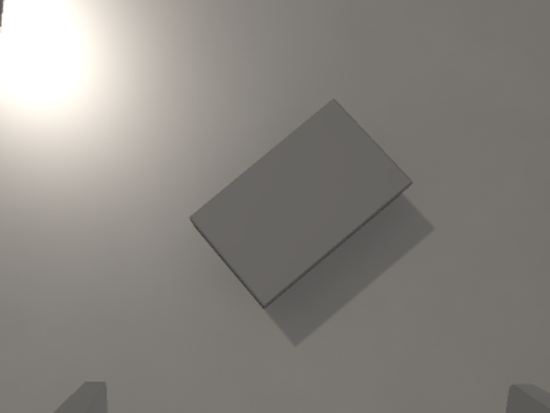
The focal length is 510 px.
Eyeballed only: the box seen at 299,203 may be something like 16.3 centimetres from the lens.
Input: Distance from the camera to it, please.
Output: About 22.2 centimetres.
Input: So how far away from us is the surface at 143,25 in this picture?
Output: About 26.5 centimetres.
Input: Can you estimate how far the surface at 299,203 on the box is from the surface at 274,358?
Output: About 7.1 centimetres.
